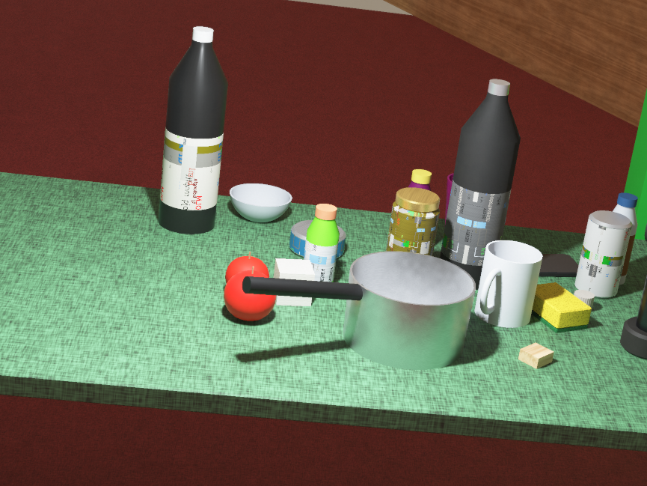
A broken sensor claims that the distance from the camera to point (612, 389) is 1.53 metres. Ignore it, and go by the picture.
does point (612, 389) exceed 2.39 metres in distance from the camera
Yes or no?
no

